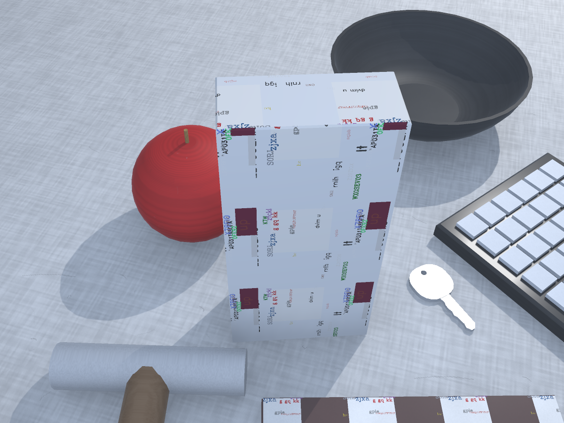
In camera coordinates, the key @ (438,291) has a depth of 16 in.
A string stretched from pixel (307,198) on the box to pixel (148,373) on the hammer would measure 5 in.
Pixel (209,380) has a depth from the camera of 14 in.
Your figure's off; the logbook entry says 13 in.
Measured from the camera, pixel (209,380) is 13 in away.
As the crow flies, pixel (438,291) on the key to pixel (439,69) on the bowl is 9 in.
